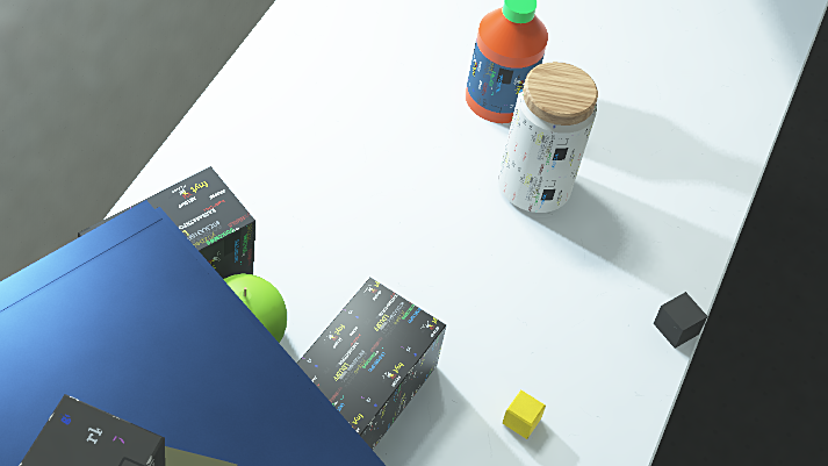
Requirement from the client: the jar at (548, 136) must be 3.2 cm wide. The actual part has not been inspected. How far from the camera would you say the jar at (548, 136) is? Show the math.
Physical size ~ 6.6 cm
Edges: (511, 126), (584, 148)
Size in pixels = sqrt((584 - 511)**2 + (148 - 126)**2) = 76 px
Focal length ~ 1440 px
Depth = focal length * physical size / size in pixels = 1440 * 6.6 / 76 = 125.1 cm
